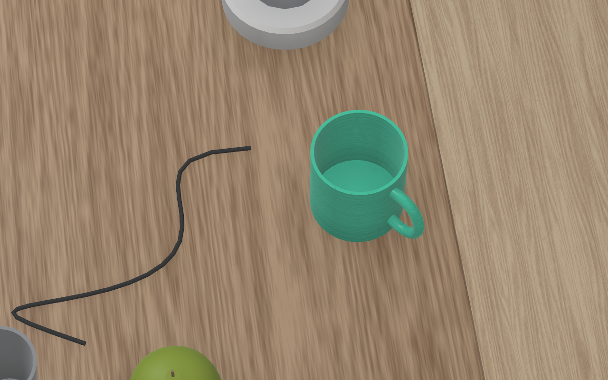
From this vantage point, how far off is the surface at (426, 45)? Around 9.5 ft.
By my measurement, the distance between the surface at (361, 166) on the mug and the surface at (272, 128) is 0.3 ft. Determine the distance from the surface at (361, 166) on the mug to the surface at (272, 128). It comes to 0.3 ft.
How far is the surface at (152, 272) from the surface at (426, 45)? It comes to 3.7 ft.
